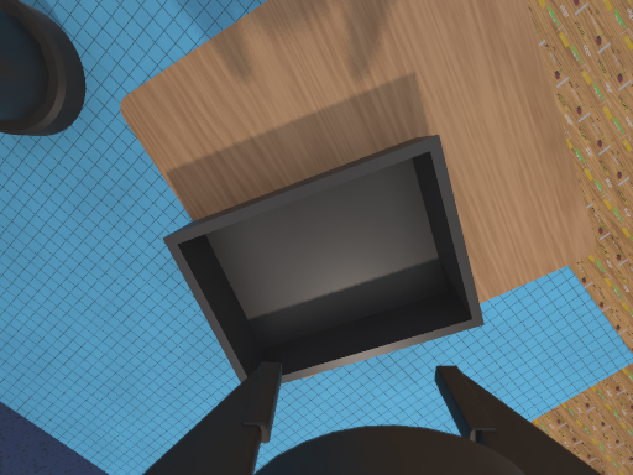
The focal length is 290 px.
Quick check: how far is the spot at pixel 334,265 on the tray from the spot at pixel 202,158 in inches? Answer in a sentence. A string stretched from the spot at pixel 334,265 on the tray to the spot at pixel 202,158 would measure 5.5 inches.
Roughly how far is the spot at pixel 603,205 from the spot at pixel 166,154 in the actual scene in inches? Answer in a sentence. From the spot at pixel 603,205 to the spot at pixel 166,154 it is 60.5 inches.
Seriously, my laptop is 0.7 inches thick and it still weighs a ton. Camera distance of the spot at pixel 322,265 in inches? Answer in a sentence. In camera coordinates, the spot at pixel 322,265 has a depth of 10.1 inches.
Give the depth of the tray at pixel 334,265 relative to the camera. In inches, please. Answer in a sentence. The depth of the tray at pixel 334,265 is 10.1 inches.
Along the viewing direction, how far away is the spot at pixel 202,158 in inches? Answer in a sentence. The distance between the lens and the spot at pixel 202,158 is 9.2 inches.
